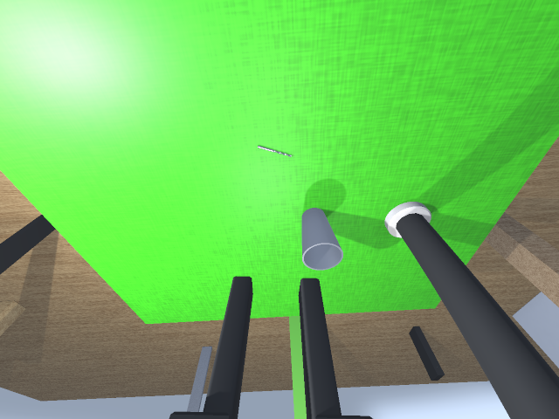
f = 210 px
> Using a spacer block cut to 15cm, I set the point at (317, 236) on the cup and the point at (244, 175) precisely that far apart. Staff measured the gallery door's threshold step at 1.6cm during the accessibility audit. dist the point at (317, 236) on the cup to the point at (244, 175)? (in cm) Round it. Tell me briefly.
It's 15cm.
